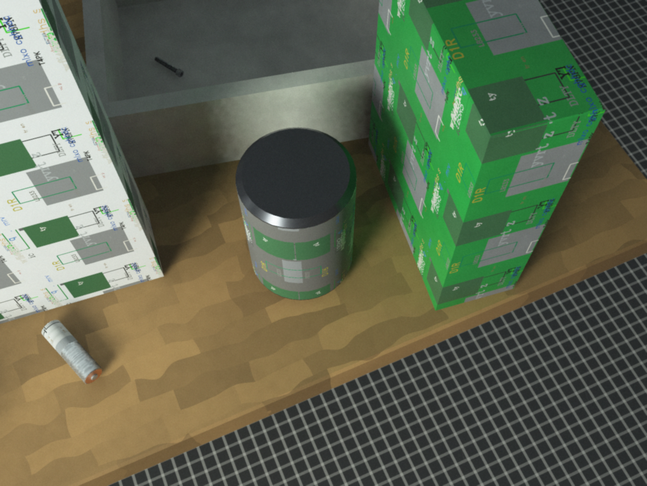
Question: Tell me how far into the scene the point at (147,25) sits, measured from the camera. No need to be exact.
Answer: ~65 centimeters.

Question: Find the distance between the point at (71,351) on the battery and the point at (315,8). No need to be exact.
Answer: ~37 centimeters.

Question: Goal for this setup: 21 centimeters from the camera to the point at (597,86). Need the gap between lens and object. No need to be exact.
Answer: ~183 centimeters.

